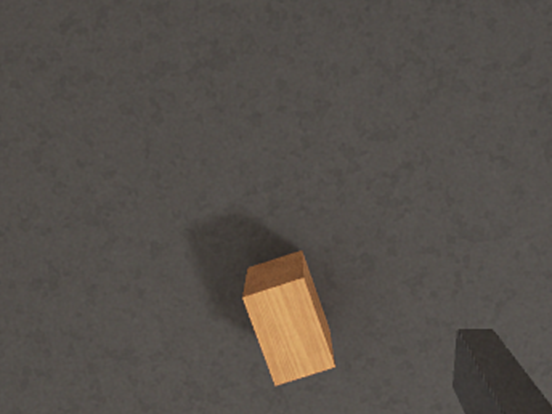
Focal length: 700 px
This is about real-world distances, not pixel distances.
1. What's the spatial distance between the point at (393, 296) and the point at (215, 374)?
~13cm
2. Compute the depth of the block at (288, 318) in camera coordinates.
~40.8cm
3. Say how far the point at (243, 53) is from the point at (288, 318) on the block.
~16.1cm
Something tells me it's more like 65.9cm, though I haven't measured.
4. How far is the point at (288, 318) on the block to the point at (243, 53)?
~16.1cm
